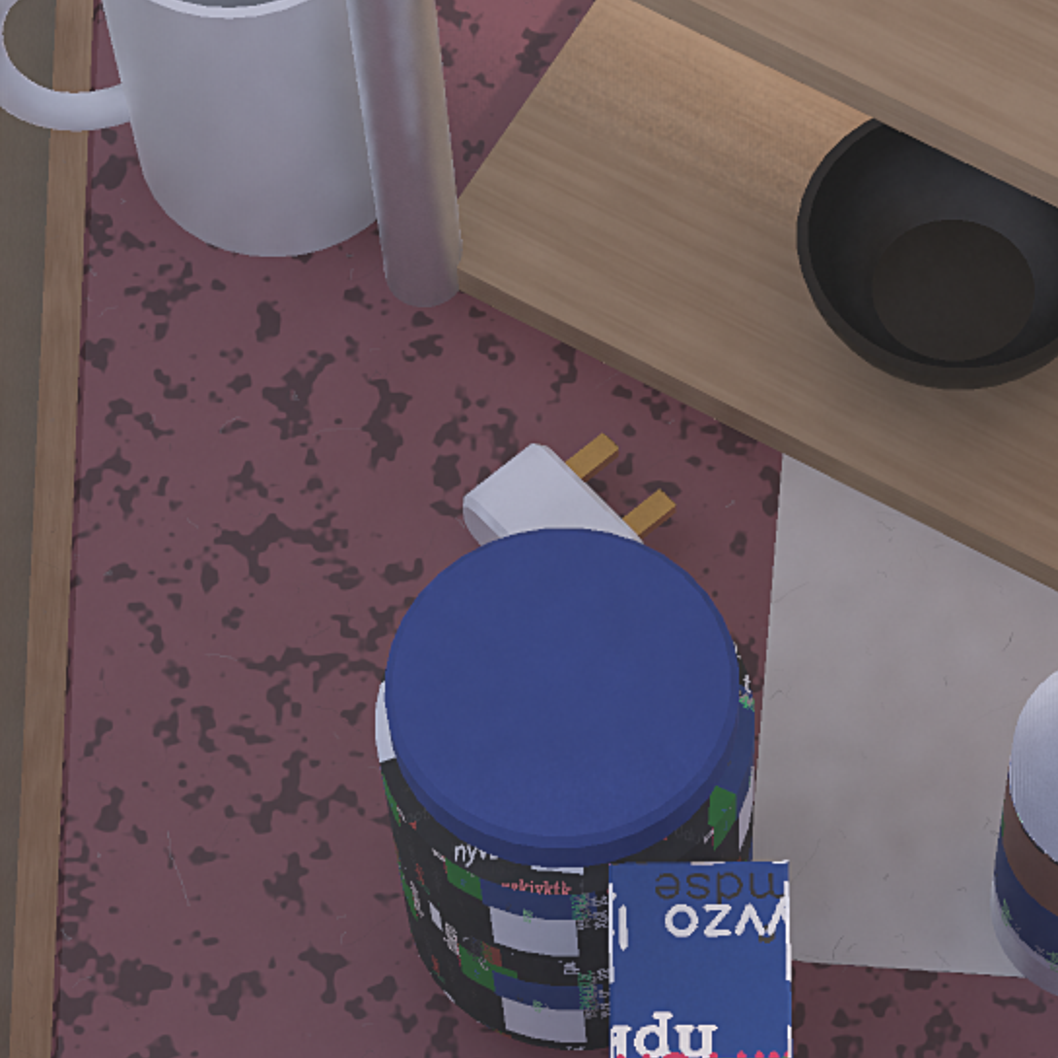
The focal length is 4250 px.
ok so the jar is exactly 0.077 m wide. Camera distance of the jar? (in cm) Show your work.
Actual size = 7.7 cm (given)
Edge pixels: (386, 788), (753, 788)
Size in pixels = 753 − 386 = 367 px
Distance from the camera = focal length × actual size ÷ size in pixels = 4250 × 7.7 ÷ 367 = 89.2 cm
